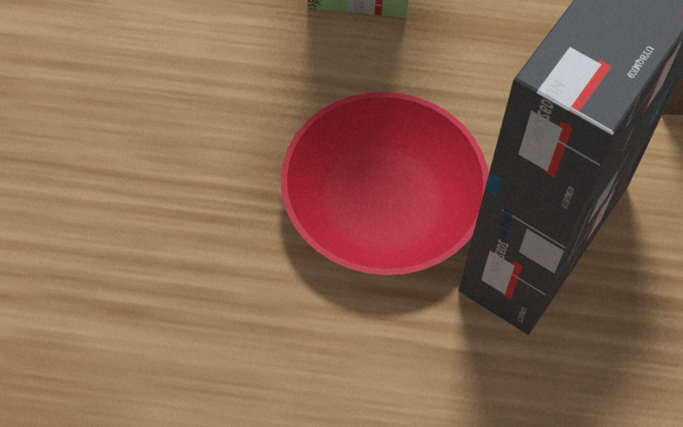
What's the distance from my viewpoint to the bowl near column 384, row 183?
~23.6 inches

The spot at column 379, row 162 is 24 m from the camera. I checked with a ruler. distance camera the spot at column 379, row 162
That 24 m doesn't fit this picture. I'd estimate 23.8 inches.

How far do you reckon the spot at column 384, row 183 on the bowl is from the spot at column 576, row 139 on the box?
~7.3 inches

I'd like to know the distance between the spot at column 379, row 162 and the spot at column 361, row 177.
~0.5 inches

